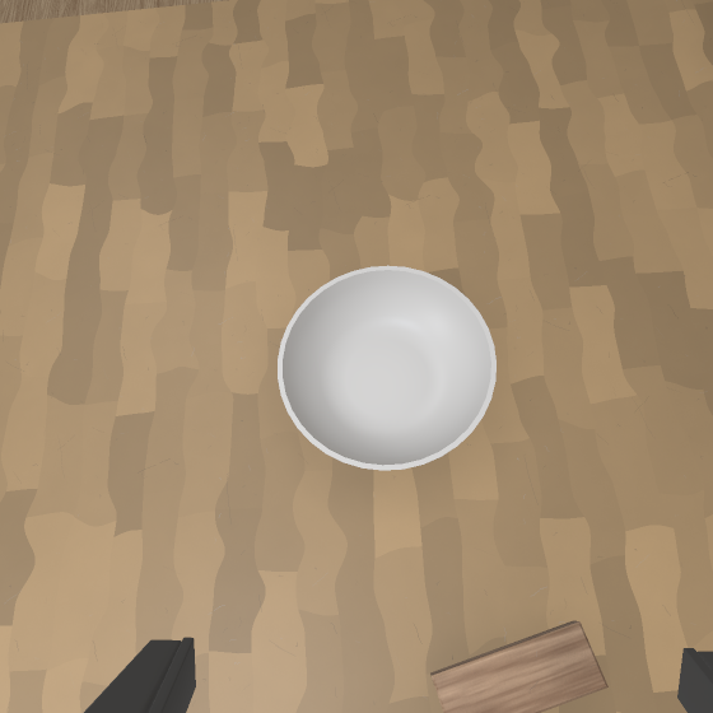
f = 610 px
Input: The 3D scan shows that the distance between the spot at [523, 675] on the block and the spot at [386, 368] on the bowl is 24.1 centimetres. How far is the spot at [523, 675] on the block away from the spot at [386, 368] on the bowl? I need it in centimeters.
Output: 24.1 centimetres.
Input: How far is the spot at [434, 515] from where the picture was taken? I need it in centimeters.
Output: Approx. 46.6 centimetres.
